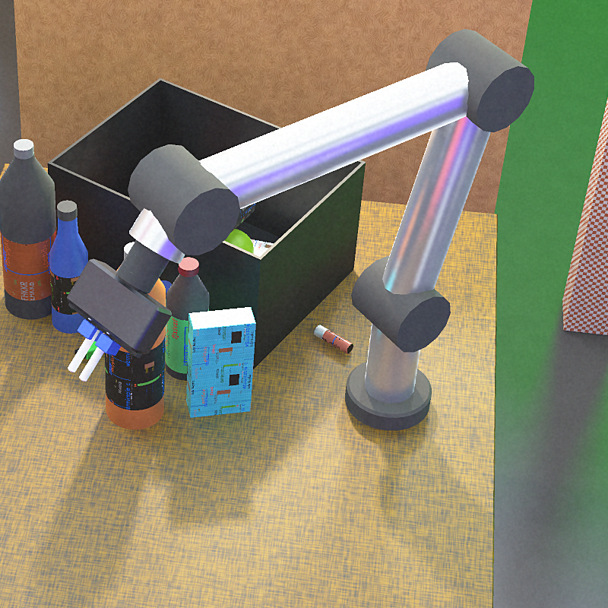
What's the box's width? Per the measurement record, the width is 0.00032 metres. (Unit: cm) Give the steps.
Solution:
0.00032 metres can't be right, so I'll go by the picture.
Depth ≈ 242.2 cm
Opposite edges: (188, 361), (252, 363)
Span in the image = √((252 - 188)² + (363 - 361)²) = 64 px
Focal length ≈ 1660 px
True span = depth × span in the image / focal length = 242.2 × 64 / 1660 = 9.3 cm
